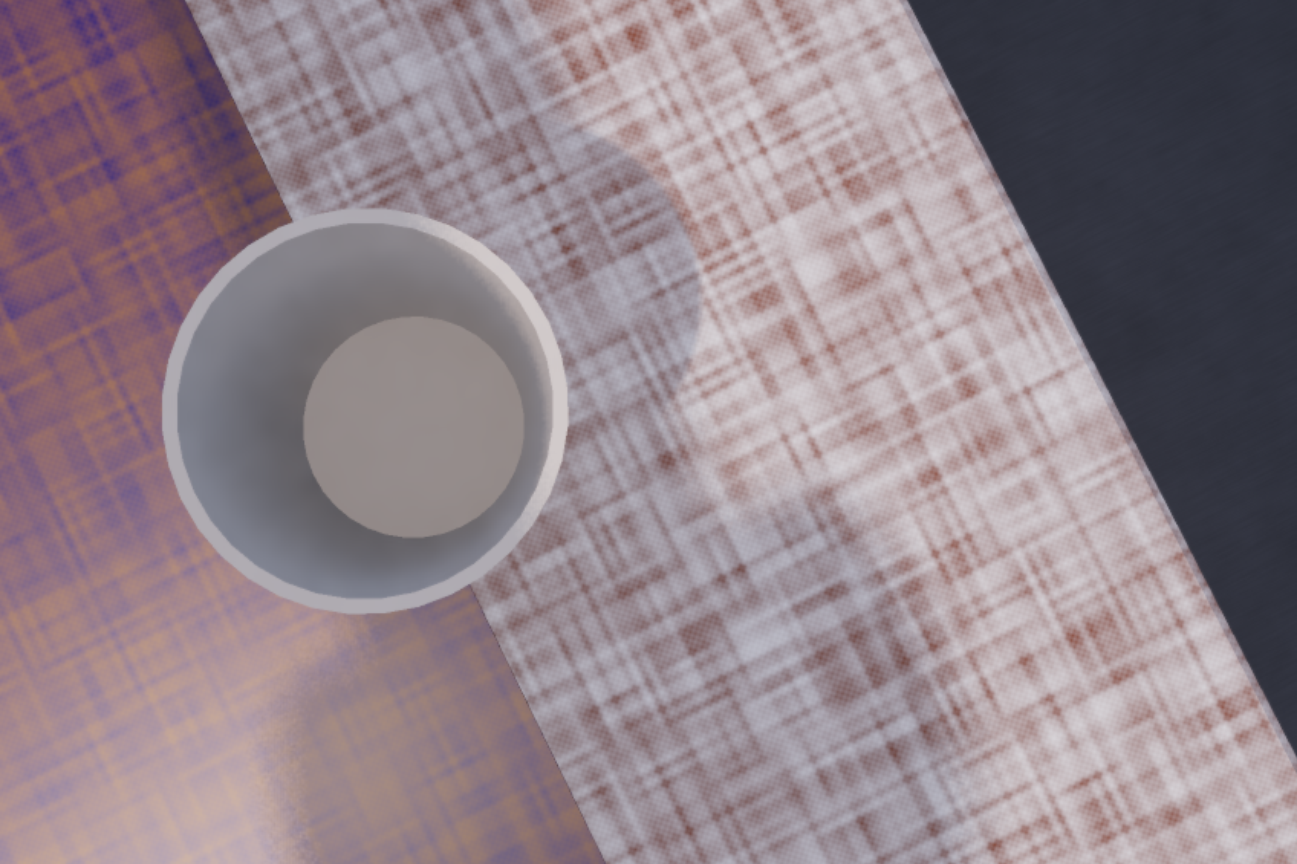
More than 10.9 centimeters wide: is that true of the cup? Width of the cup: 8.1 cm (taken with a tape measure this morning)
No
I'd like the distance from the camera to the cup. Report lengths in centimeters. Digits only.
63.3
